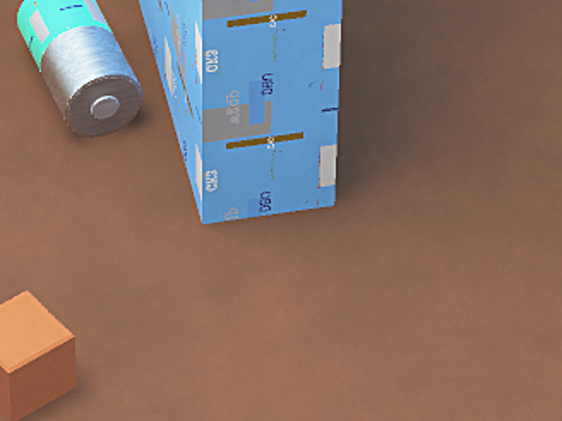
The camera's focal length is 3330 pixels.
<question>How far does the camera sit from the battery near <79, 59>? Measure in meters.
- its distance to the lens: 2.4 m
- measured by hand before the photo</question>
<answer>2.4 m</answer>
